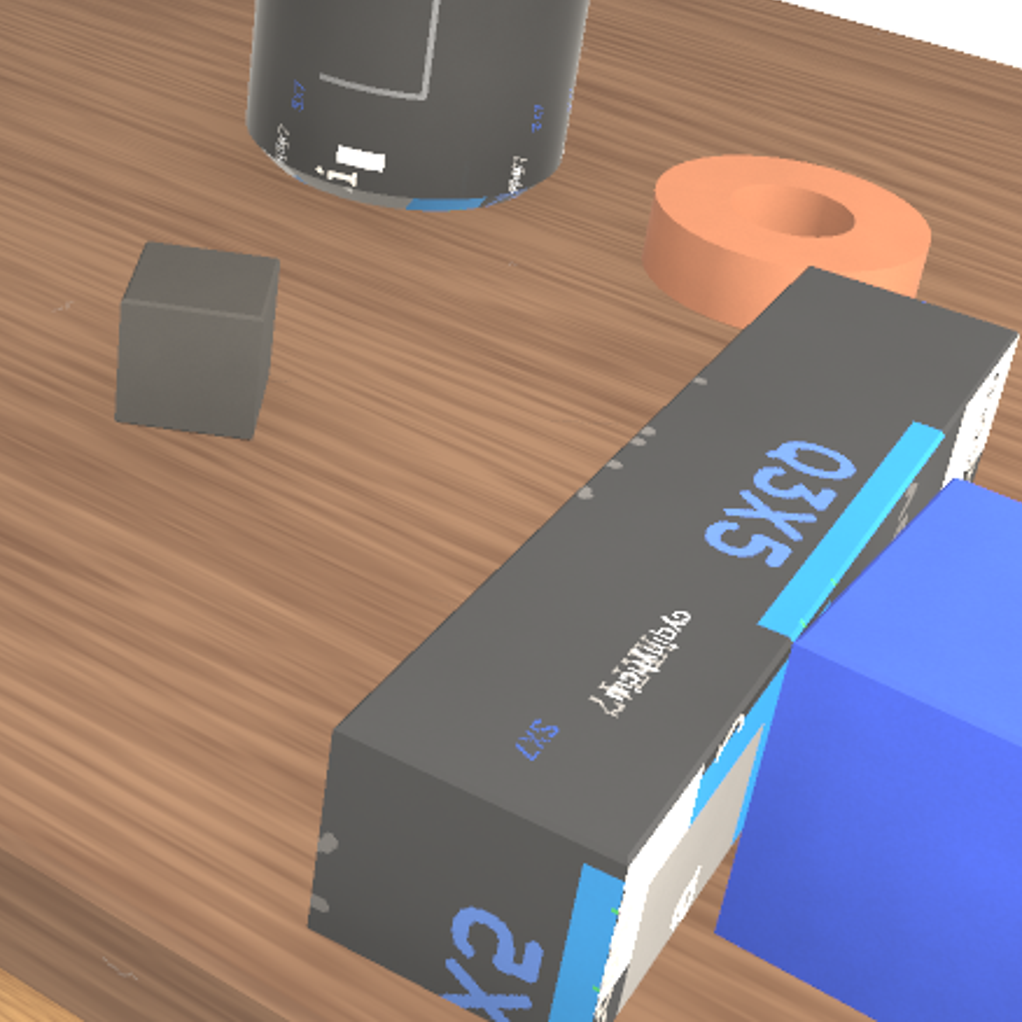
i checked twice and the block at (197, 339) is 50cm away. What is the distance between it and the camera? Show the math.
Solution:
Depth: about 50.0 cm, as given
Answer: 50.0 cm
